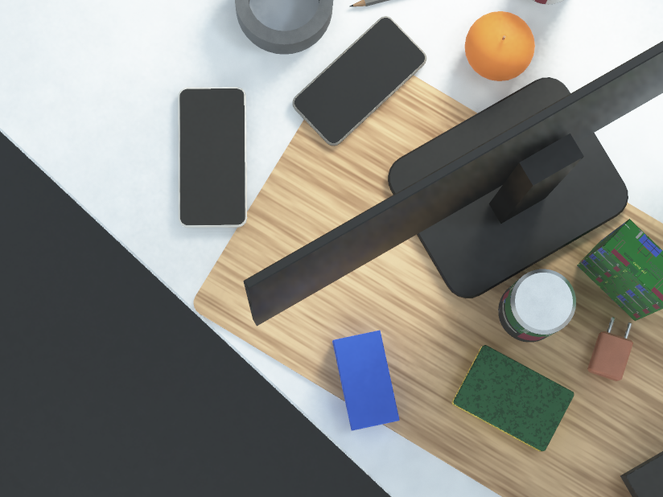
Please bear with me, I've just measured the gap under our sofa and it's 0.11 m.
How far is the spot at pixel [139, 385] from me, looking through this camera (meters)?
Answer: 2.89 m.
